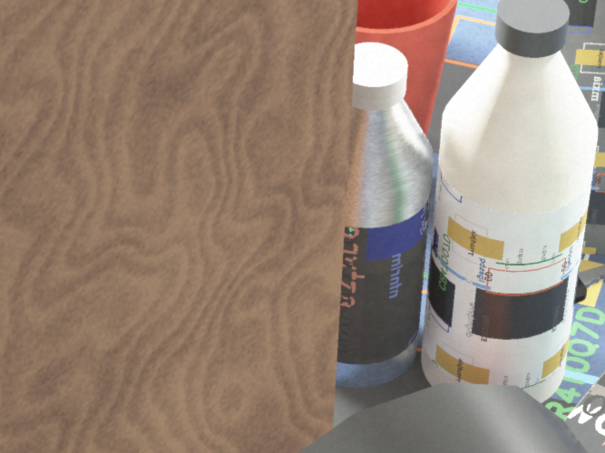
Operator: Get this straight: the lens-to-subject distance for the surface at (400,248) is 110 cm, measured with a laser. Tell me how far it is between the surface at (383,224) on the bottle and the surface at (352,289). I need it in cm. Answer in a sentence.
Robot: The surface at (383,224) on the bottle and the surface at (352,289) are 3.8 cm apart.
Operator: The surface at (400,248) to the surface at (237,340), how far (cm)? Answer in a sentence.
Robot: The segment joining the surface at (400,248) and the surface at (237,340) has a length of 14.6 cm.
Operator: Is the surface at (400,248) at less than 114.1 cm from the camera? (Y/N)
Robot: Y
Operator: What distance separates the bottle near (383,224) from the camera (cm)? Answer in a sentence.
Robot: In camera coordinates, the bottle near (383,224) has a depth of 108.6 cm.
